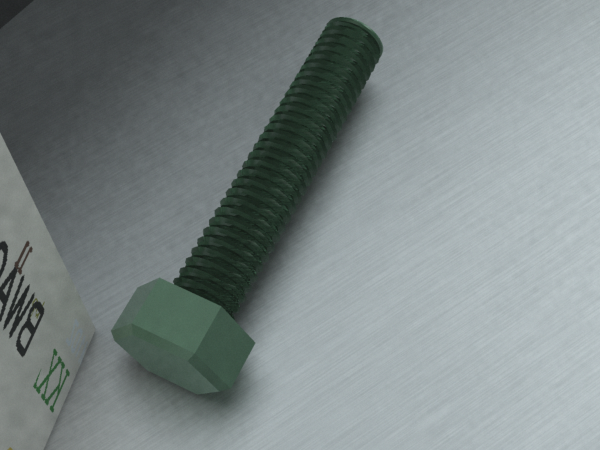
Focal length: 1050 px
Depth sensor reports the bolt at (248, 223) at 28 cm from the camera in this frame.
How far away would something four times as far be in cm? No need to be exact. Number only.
112
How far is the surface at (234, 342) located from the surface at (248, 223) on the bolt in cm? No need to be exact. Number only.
3
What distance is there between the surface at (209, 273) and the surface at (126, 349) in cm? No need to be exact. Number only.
3
